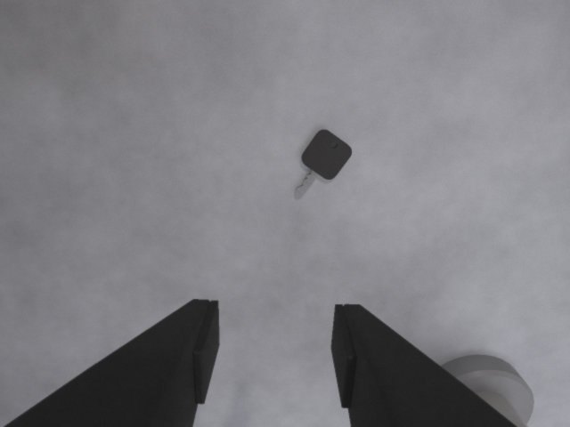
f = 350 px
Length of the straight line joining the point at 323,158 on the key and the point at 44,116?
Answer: 187 mm.
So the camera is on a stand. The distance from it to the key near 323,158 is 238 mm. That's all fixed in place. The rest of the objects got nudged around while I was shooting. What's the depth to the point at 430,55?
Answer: 219 mm.
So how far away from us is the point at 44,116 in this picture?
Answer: 233 mm.
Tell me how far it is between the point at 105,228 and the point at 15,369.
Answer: 167 mm.
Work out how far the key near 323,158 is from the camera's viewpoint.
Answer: 238 mm.
